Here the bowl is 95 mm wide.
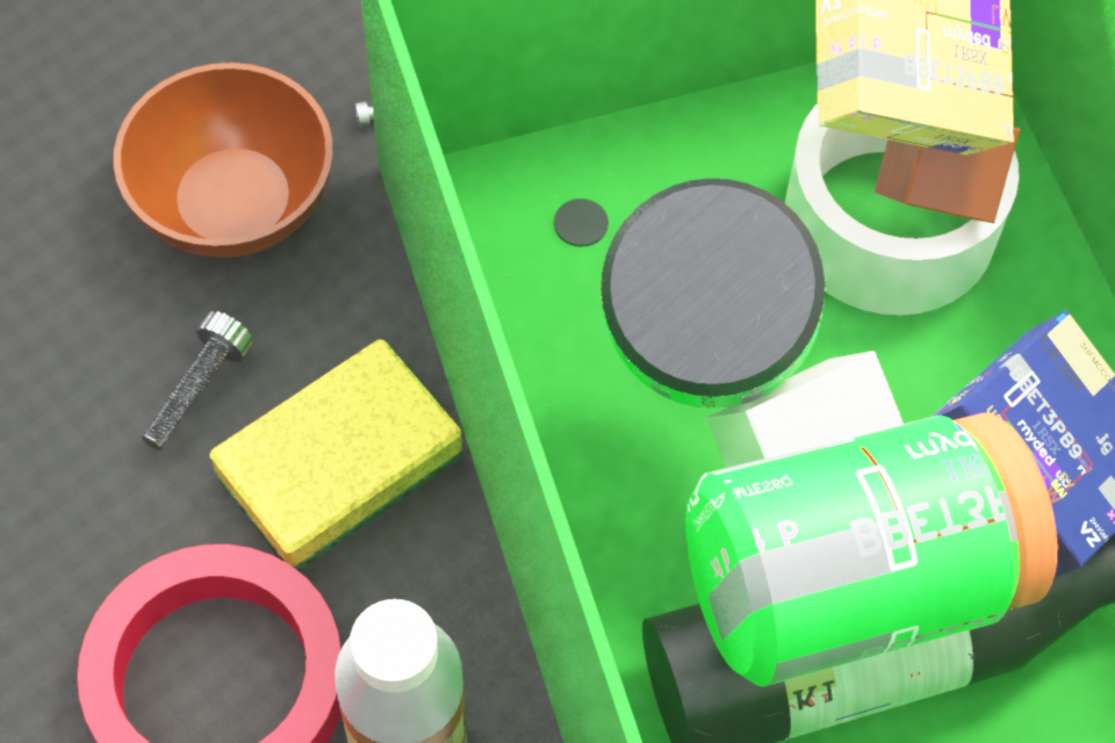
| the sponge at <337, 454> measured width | 62 mm |
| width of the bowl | 95 mm |
